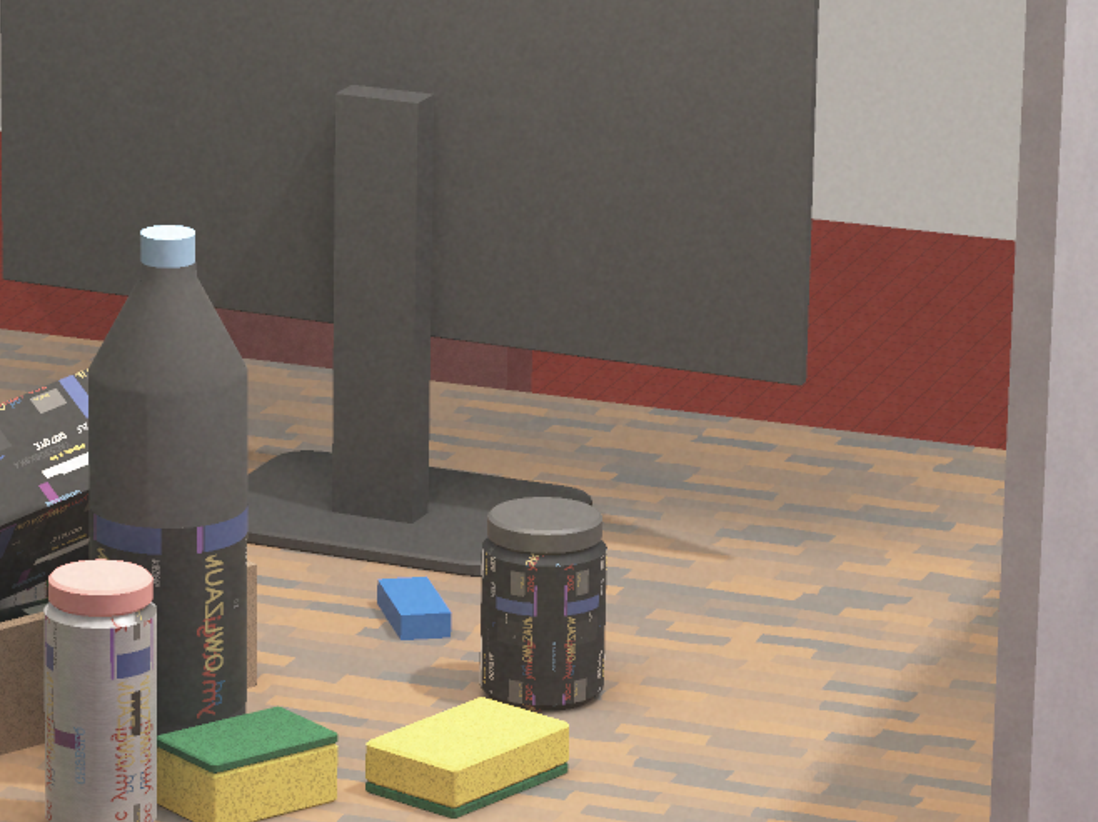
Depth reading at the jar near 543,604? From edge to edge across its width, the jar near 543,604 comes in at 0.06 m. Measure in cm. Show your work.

Actual size: about 6.0 cm (as stated)
Edge pixels: (480, 603), (604, 605)
Size in pixels = sqrt((604 - 480)^2 + (605 - 603)^2) = 124 px
Focal length: about 6290 px
Depth = focal length * actual size / size in pixels = 6290 * 6.0 / 124 = 304.4 cm
